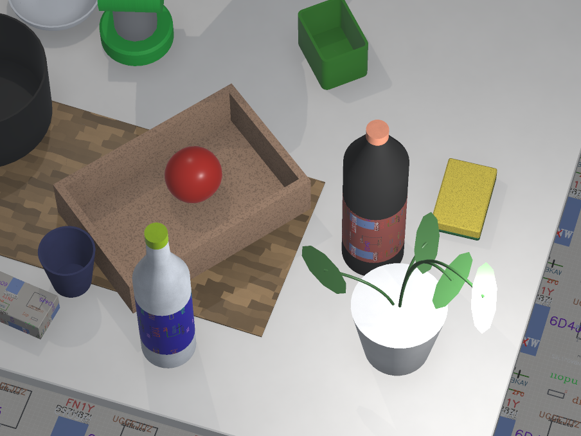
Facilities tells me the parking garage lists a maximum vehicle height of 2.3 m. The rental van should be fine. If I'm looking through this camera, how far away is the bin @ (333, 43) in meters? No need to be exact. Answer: 3.5
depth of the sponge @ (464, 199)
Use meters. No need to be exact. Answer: 3.3
